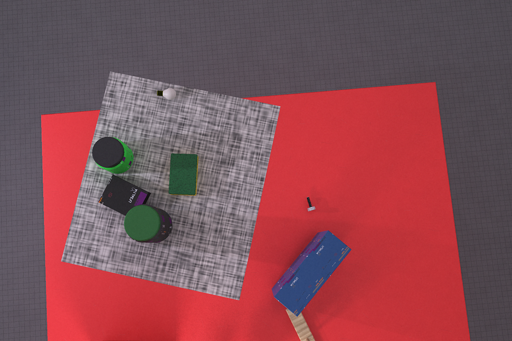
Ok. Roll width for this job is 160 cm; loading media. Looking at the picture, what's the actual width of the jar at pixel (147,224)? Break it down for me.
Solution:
Distance from the camera: about 111.7 cm
Edge pixels: (148, 204), (148, 242)
Size in the image = 242 - 204 = 38 px
Focal length: about 530 px
Physical size = distance from the camera * size in the image / focal length = 111.7 * 38 / 530 = 8.0 cm
